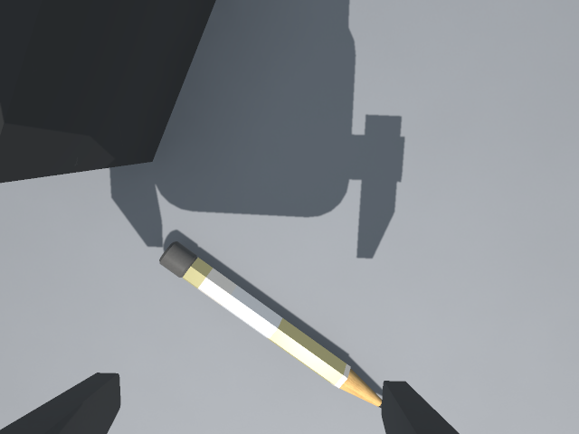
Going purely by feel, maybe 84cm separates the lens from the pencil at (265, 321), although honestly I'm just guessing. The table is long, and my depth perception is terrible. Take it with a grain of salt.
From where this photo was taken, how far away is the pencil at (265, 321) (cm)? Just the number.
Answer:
15.5
